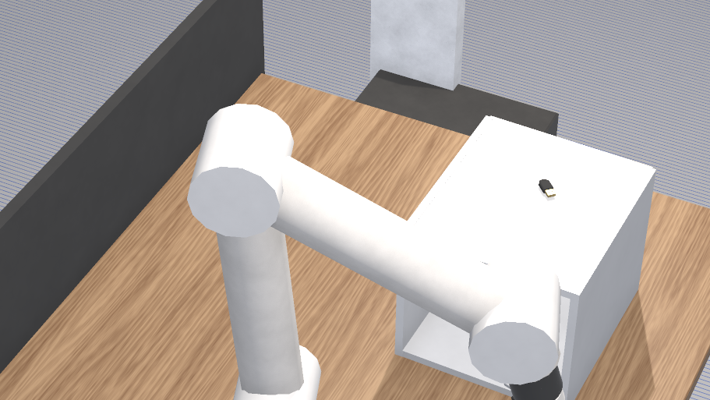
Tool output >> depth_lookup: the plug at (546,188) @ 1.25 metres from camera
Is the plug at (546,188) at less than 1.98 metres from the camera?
yes
